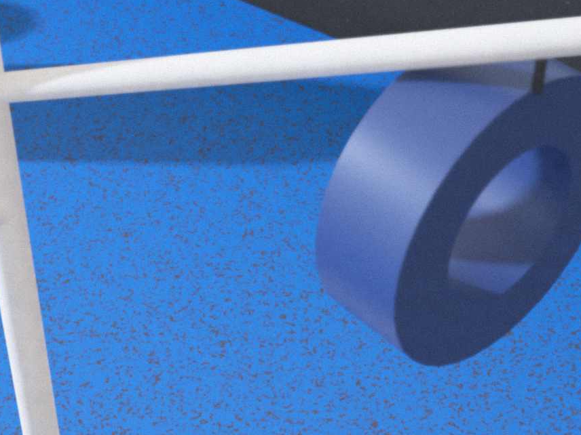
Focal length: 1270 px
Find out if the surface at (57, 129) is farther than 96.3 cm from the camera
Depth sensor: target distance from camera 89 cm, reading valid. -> no
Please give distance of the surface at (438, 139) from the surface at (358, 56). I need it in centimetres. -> about 2.4 cm
